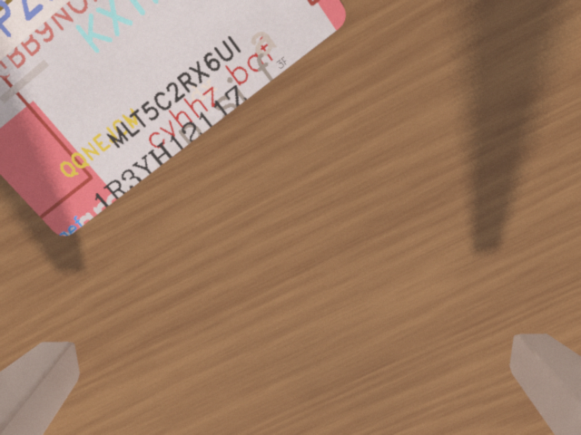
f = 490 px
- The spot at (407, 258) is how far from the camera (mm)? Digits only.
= 124
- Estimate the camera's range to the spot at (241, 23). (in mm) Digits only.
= 107
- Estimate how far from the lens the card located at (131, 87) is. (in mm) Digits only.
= 110
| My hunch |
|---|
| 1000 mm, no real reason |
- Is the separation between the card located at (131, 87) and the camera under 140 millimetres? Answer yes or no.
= Yes
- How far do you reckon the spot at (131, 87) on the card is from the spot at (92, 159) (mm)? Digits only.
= 20
